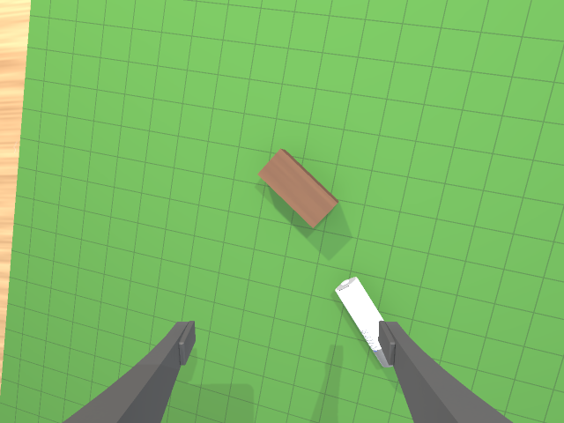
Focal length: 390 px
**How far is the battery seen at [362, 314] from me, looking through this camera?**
0.209m.

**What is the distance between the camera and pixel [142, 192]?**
0.244m.

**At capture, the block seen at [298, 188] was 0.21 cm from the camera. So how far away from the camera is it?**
About 0.209m, going by the photo. Is 0.21 cm a typo?

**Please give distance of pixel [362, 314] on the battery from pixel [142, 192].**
0.152m.

